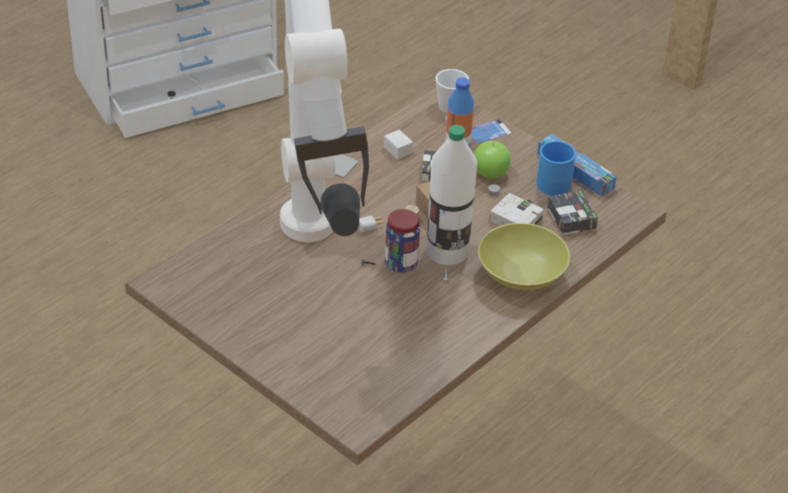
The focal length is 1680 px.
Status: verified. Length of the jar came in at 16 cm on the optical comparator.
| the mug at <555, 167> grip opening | 9 cm. |
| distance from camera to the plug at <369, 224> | 423 cm. |
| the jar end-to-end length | 16 cm. |
